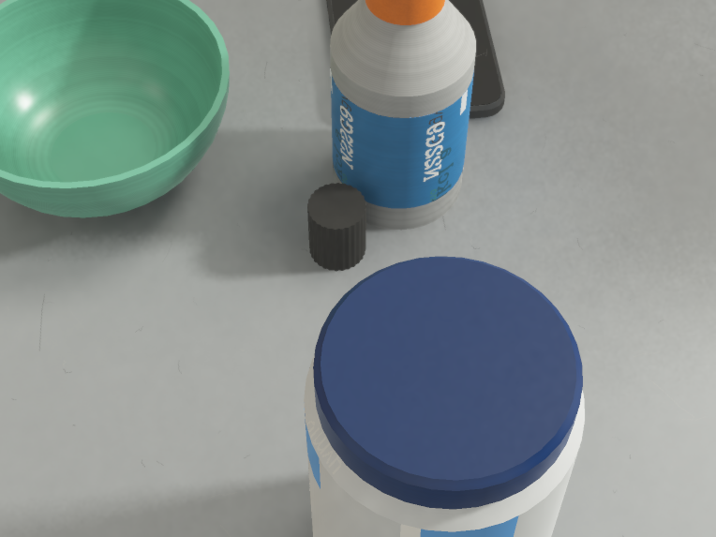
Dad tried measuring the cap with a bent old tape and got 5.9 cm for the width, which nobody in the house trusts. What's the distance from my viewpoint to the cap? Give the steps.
Actual size ≈ 2.3 cm
Edges: (308, 226), (365, 226)
Size in the image = 365 − 308 = 57 px
Focal length ≈ 1240 px
Distance from the camera = focal length × actual size / size in the image = 1240 × 2.3 / 57 = 50.0 cm
